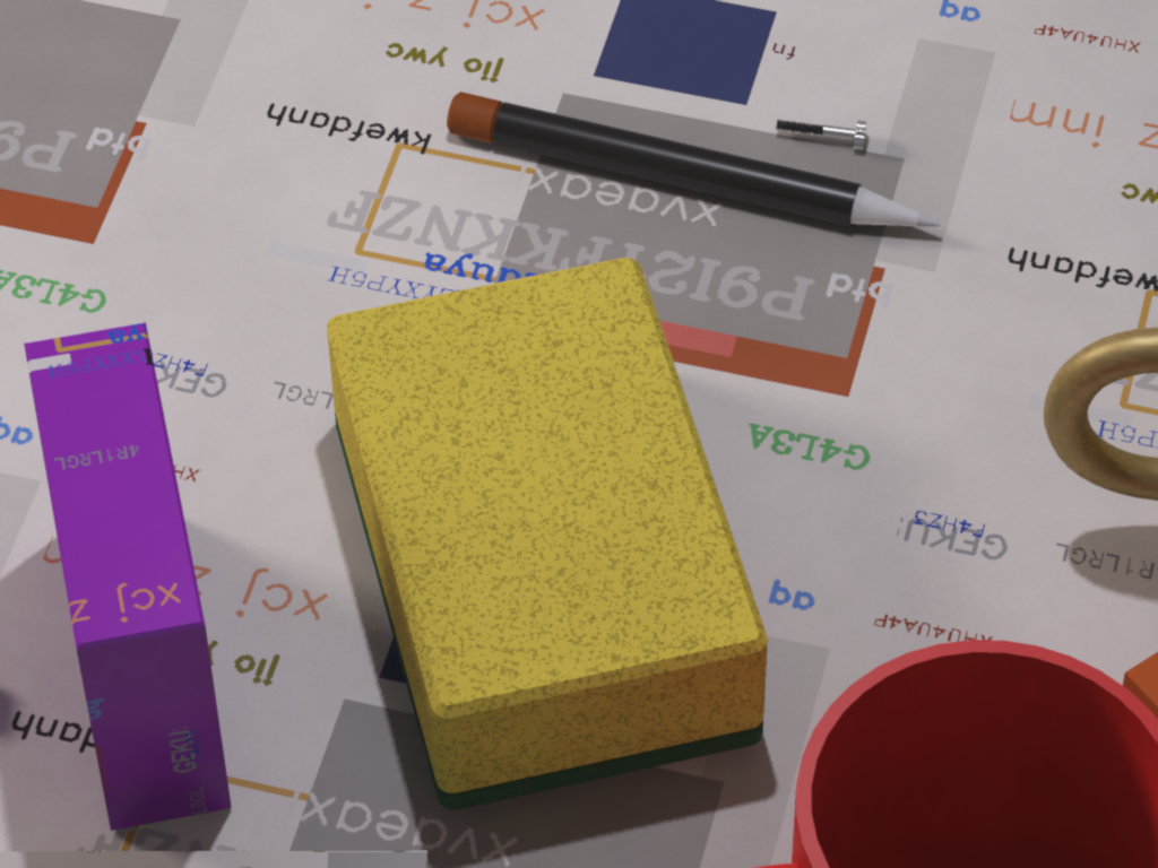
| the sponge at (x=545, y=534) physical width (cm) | 8 |
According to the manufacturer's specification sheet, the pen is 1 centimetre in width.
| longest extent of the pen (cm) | 12 |
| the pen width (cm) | 1 |
